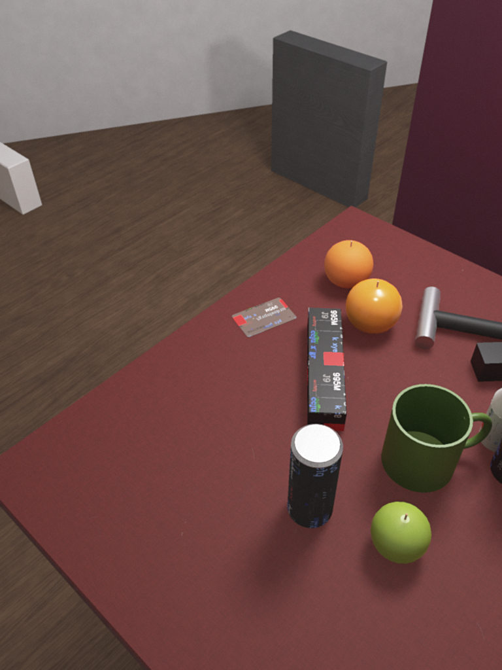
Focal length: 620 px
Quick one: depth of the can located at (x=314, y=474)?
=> 0.629 metres
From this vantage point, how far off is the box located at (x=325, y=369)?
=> 0.832 metres
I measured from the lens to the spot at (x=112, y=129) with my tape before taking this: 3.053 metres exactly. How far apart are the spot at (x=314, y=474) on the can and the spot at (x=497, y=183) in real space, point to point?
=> 0.771 metres
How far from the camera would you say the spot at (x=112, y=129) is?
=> 3.053 metres
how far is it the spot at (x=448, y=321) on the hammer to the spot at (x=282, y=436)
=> 0.313 metres
